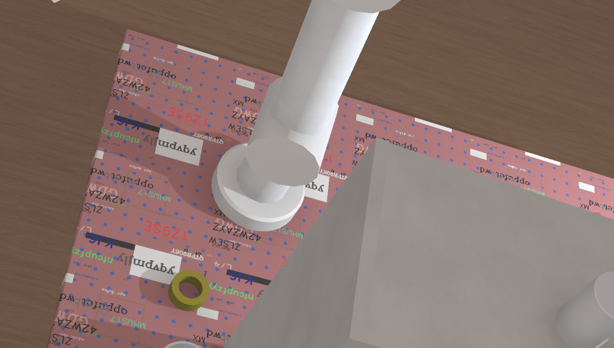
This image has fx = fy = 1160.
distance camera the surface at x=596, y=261 111.8 centimetres
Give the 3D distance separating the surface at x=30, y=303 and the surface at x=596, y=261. 153.3 centimetres
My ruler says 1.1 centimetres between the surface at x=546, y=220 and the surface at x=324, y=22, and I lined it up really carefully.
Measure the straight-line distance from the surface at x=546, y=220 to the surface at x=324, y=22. 1.1 centimetres can't be right. It looks like about 34.6 centimetres.
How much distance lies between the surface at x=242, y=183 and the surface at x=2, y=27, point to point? 133.4 centimetres
